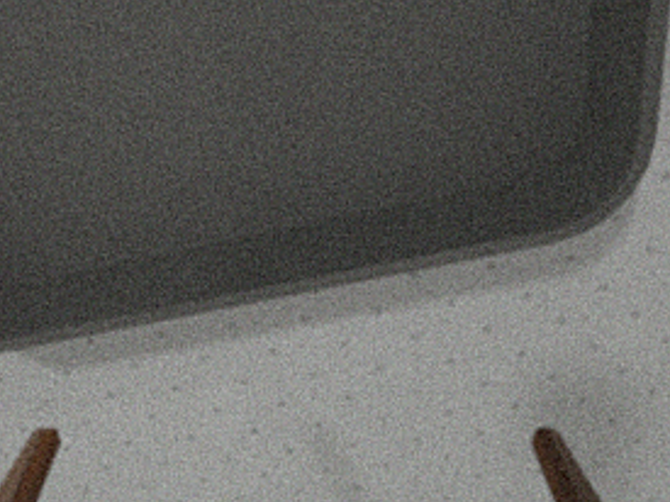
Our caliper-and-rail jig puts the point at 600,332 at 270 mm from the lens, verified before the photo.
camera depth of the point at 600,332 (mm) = 270
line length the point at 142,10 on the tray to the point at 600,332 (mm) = 204
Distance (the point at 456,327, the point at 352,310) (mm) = 43
